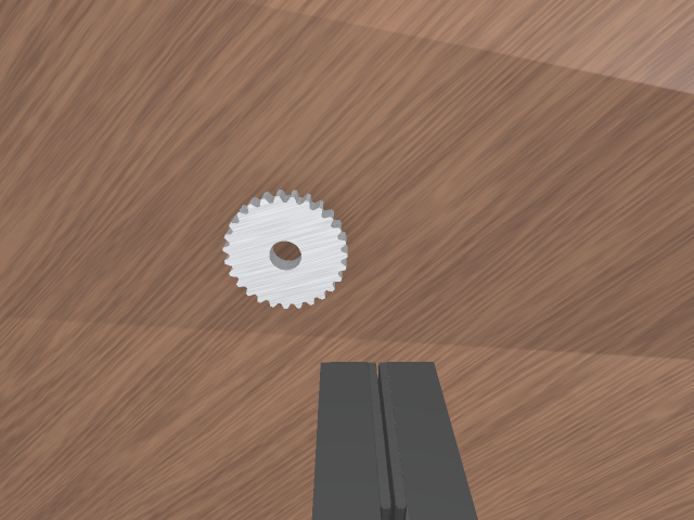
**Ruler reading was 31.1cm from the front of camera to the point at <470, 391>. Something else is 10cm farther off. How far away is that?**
41.1cm

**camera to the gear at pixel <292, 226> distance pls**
Approximately 24.7cm

